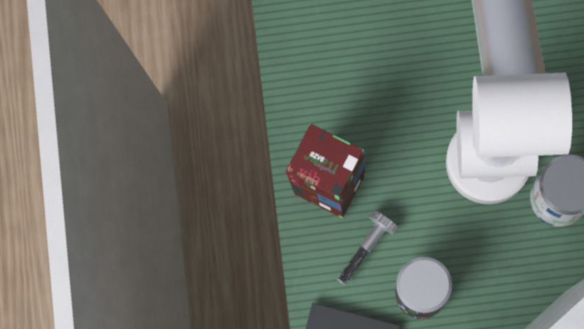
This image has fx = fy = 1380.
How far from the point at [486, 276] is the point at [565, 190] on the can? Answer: 0.17 m
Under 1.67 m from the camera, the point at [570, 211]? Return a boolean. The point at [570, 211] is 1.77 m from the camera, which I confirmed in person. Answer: false
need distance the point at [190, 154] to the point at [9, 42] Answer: 0.43 m
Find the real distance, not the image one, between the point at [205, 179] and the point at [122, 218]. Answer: 0.67 m
